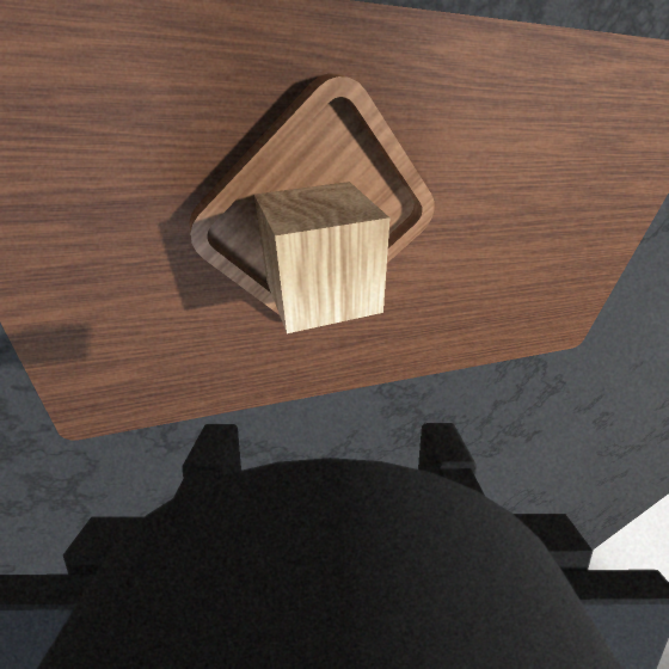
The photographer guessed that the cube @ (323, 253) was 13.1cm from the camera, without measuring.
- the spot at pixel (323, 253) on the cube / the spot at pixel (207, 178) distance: 6.2cm
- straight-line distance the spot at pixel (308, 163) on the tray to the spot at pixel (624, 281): 27cm
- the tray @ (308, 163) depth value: 17.4cm
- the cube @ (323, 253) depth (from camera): 15.2cm
